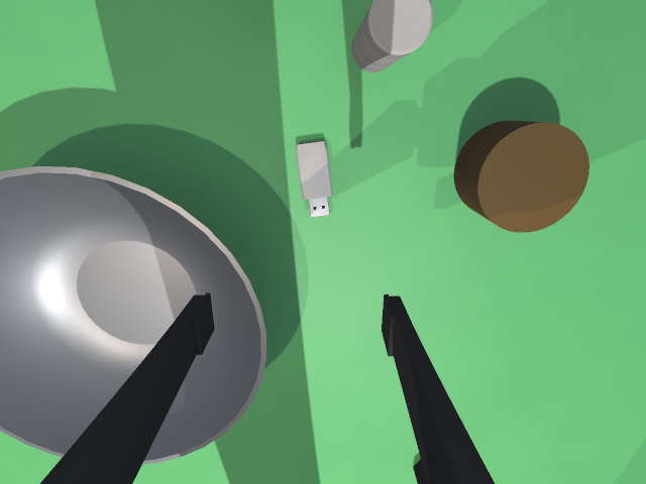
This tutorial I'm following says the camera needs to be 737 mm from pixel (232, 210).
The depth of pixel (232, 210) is 228 mm.
